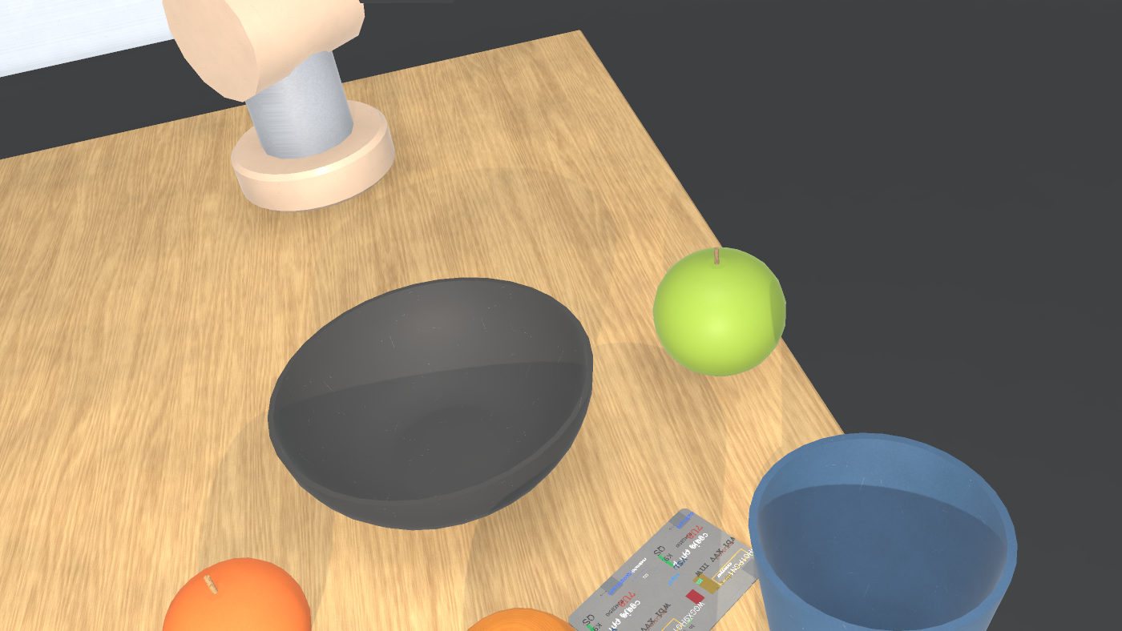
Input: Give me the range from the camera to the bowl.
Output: Somewhere near 57.6 cm.
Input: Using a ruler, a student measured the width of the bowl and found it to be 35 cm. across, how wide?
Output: According to the information above, 35 cm.
